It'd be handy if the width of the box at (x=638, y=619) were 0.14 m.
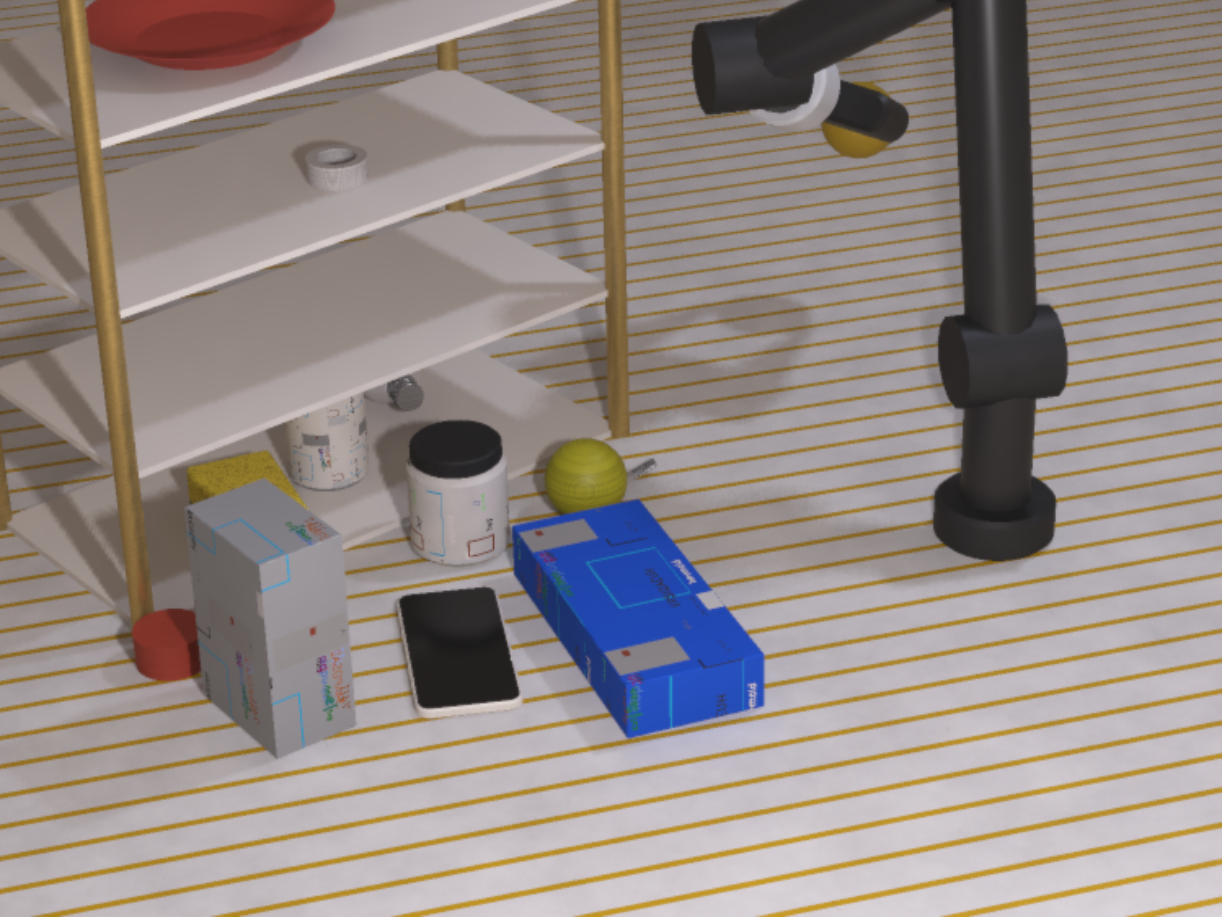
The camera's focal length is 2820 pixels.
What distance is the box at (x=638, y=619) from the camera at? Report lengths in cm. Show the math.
True size ≈ 11.4 cm
Edge pixels: (573, 660), (696, 575)
Size in pixels = √((696 - 573)² + (660 - 575)²) = 150 px
Distance from the camera = focal length × true size / size in pixels = 2820 × 11.4 / 150 = 214.3 cm
